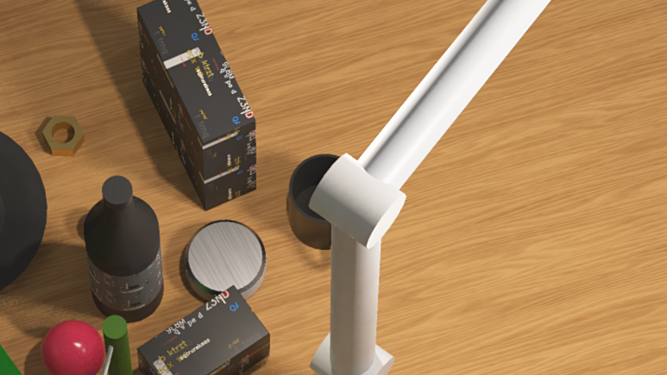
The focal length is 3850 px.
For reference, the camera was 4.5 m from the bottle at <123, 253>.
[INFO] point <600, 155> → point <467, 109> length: 0.18 m
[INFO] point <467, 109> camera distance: 4.82 m
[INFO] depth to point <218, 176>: 4.68 m
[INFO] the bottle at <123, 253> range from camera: 4.5 m
